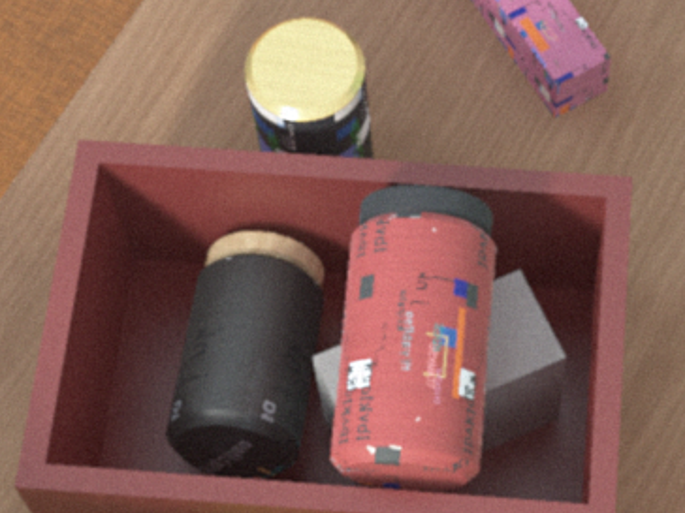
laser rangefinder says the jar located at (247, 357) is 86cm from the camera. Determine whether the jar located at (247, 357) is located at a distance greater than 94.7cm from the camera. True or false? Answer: false
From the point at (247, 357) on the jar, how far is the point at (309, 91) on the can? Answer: approx. 12.5cm
